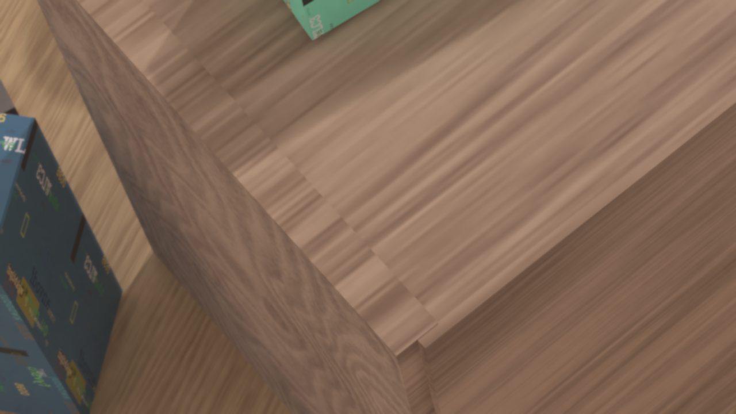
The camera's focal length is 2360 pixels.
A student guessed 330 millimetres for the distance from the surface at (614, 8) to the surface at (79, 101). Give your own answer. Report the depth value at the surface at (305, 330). approximately 790 millimetres
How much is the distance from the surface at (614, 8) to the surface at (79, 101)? approximately 373 millimetres
